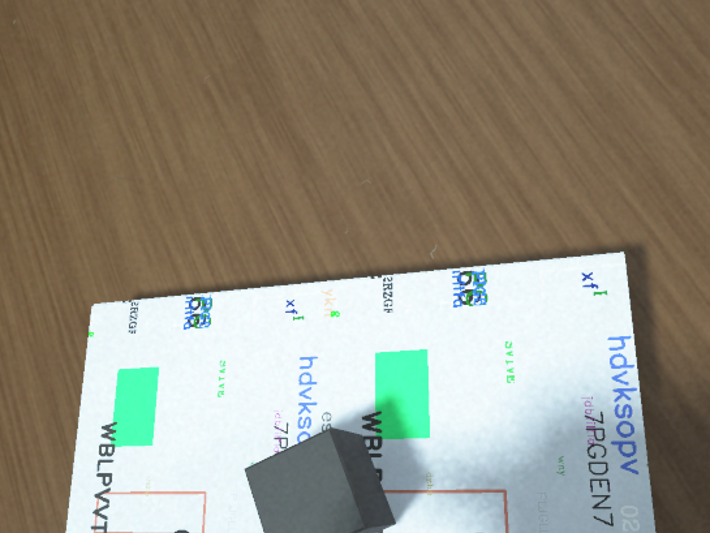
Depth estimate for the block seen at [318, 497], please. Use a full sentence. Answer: The depth at the block seen at [318, 497] is 17.6 cm.
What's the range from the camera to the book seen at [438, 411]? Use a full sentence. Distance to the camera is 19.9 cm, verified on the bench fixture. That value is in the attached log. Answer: Seen from the camera, the book seen at [438, 411] lies at a depth of 19.9 cm.
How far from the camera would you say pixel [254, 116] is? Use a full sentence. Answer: The camera sees pixel [254, 116] at a depth of 27.3 cm.
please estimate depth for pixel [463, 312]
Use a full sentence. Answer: The camera is separated from pixel [463, 312] by 20.5 cm.
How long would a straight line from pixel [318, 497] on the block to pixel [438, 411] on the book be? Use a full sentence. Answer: Measured point to point, pixel [318, 497] on the block and pixel [438, 411] on the book are 4.3 cm apart.
